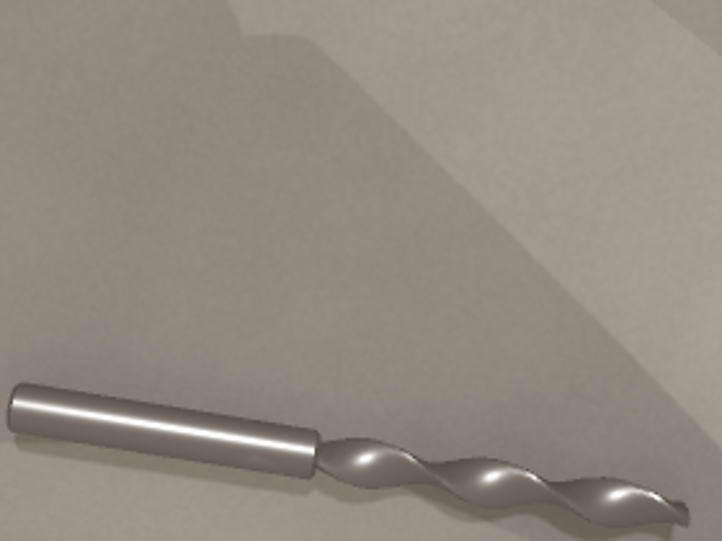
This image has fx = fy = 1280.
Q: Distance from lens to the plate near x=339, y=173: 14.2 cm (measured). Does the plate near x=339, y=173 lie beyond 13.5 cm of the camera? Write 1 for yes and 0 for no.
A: 1
